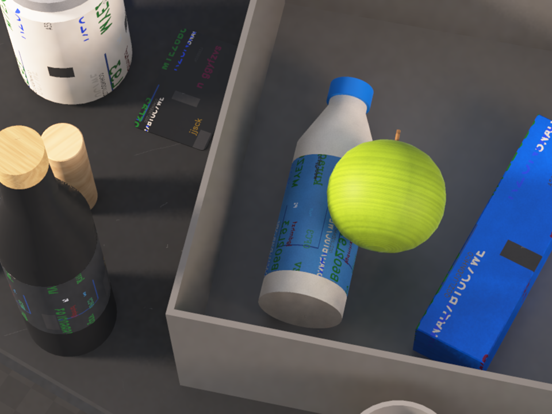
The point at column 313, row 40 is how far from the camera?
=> About 1.22 m from the camera.
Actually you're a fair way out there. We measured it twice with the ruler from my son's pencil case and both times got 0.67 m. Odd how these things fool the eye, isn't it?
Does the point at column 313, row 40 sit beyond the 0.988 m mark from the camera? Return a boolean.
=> False
